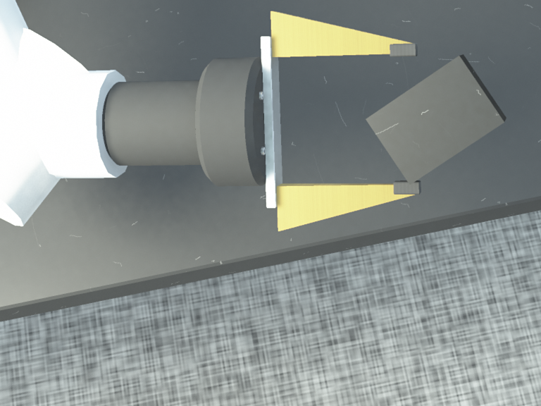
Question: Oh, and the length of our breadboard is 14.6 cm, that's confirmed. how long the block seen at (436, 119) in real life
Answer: Approximately 6.9 cm.

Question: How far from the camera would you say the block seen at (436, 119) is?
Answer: Approximately 68.7 cm.

